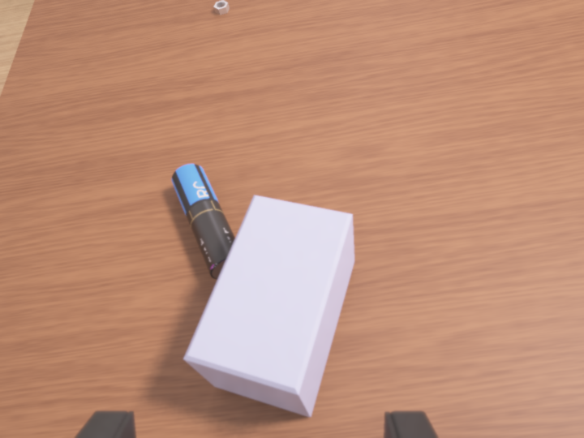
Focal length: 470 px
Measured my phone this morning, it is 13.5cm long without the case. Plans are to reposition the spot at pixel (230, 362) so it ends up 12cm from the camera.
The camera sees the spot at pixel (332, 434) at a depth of 19cm.
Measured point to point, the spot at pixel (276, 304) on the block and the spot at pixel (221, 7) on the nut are 26.1cm apart.
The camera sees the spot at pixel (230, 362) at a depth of 16.6cm.
